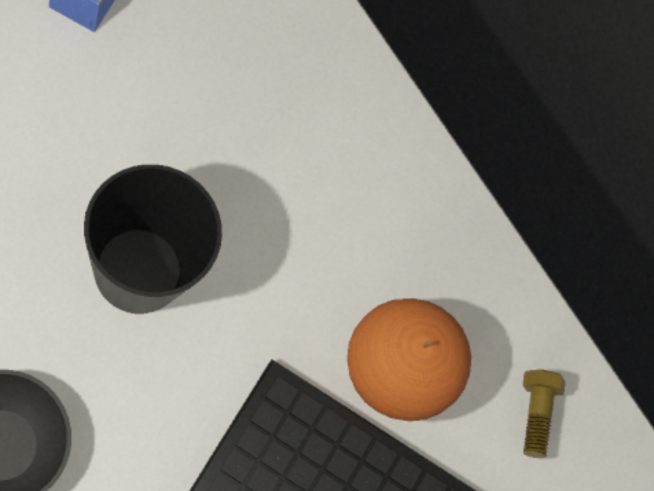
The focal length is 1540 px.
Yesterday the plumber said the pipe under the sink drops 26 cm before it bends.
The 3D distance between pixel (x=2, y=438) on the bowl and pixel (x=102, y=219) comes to 15.6 cm.
